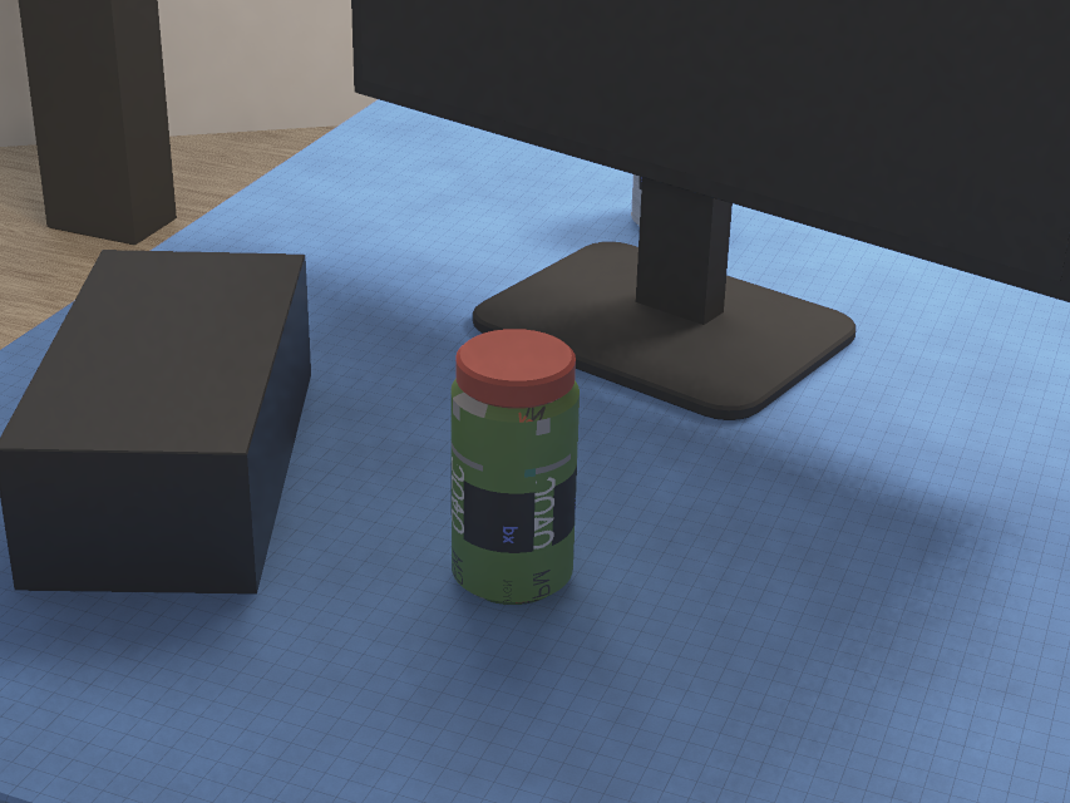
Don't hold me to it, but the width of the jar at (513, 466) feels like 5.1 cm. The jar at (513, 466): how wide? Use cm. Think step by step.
Depth ≈ 85.0 cm
Endpoints: (452, 466), (576, 466)
Size in the image = 576 − 452 = 124 px
Focal length ≈ 1720 px
True size = depth × size in the image / focal length = 85.0 × 124 / 1720 = 6.1 cm
